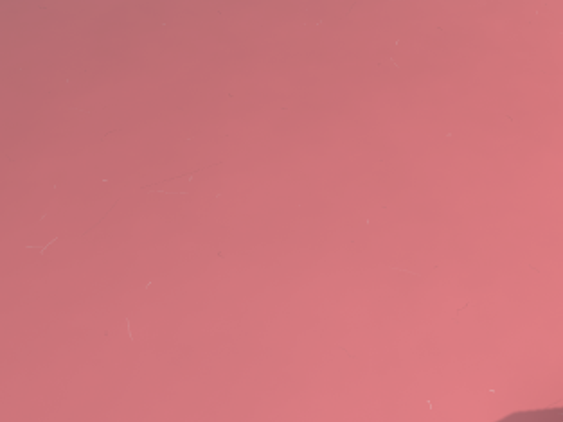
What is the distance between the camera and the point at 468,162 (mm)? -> 320
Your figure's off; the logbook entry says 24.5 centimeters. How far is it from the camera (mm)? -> 245
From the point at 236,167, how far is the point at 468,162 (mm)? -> 111
